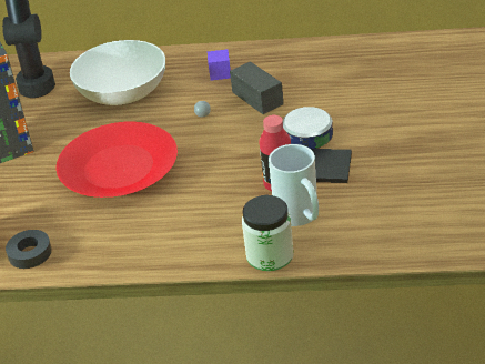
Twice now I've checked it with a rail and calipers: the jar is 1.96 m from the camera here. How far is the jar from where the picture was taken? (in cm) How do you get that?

Distance from the camera = 196.0 cm (as stated)
No estimate is needed, so the answer is 196.0 cm.
